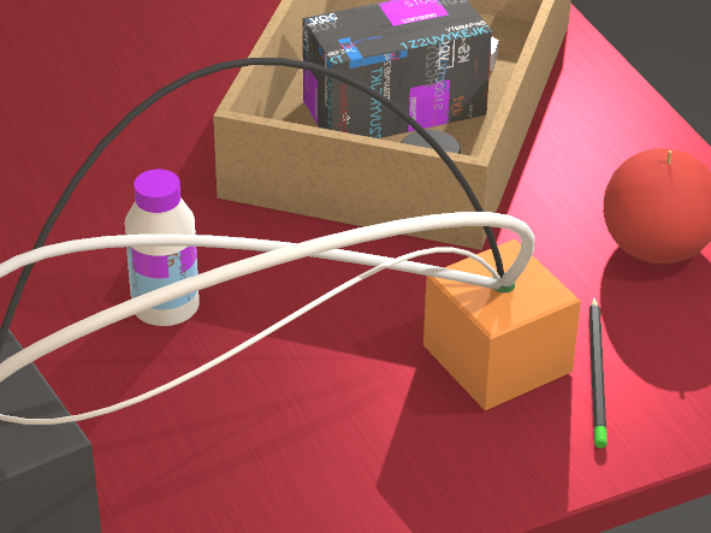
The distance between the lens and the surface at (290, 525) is 121 centimetres.
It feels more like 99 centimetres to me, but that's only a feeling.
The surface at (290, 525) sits 121 centimetres from the camera.
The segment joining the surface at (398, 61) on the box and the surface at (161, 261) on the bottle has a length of 27 centimetres.
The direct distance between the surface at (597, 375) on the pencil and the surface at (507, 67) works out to 36 centimetres.
